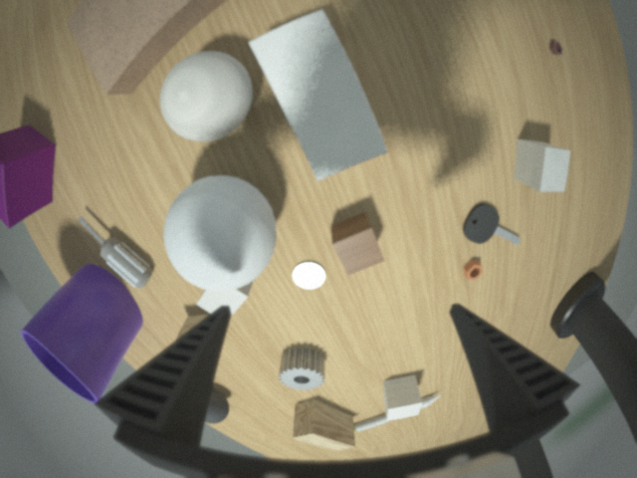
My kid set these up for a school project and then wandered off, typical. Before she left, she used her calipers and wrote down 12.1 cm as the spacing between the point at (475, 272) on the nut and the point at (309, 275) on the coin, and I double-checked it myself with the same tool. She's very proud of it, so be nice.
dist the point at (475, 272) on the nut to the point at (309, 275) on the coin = 12.1 cm
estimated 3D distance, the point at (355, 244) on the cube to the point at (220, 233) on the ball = 6.8 cm
